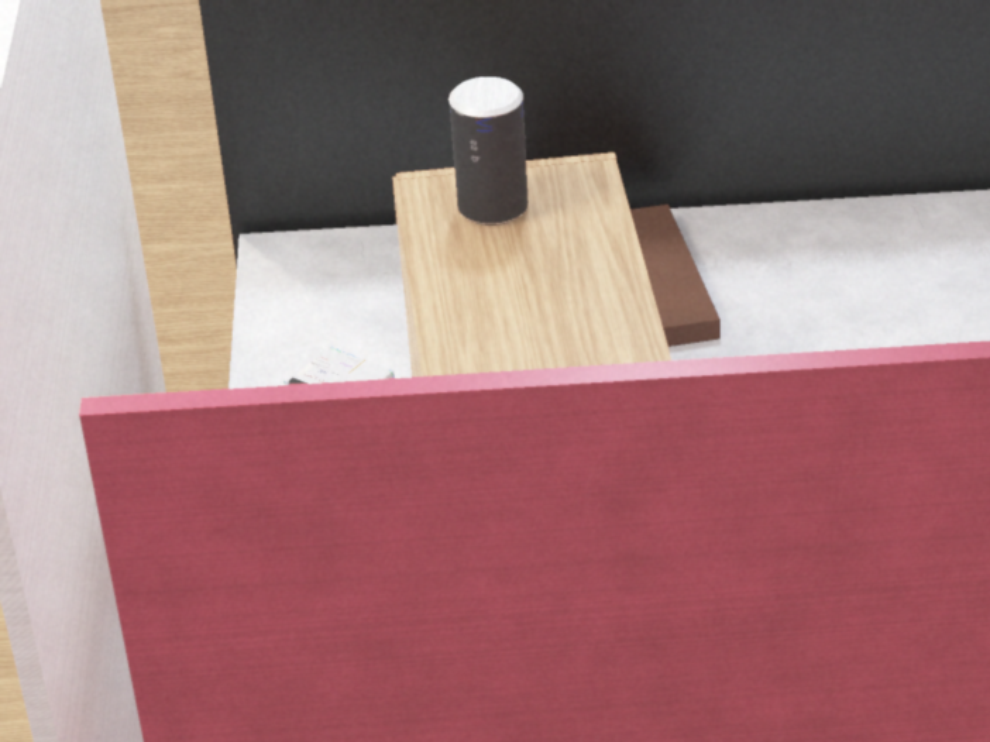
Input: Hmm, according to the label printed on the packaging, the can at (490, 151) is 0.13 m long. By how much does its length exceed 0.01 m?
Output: 0.12 m
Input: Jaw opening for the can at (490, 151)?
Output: ~0.06 m
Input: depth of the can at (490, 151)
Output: ~2.25 m
